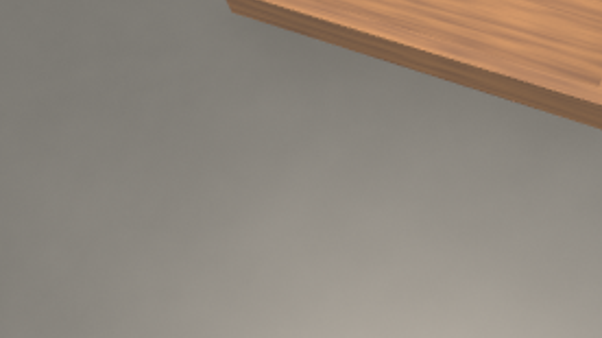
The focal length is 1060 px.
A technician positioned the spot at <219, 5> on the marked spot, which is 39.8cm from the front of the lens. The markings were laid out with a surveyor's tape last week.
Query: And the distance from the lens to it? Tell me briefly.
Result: It's 39.8cm.
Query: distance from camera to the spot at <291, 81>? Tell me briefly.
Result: 37.6cm.
